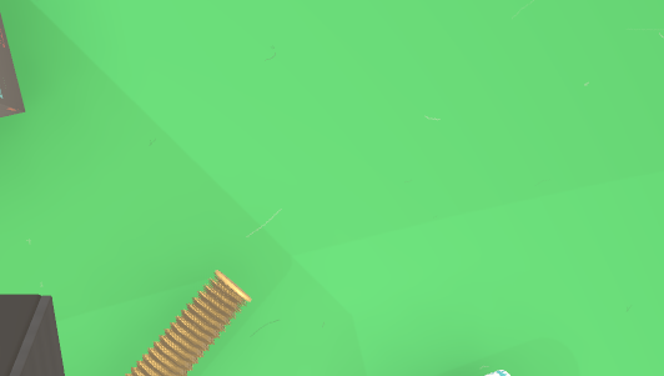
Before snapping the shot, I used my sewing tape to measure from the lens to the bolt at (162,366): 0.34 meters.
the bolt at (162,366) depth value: 0.34 meters
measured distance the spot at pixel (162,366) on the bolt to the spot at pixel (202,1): 0.13 meters
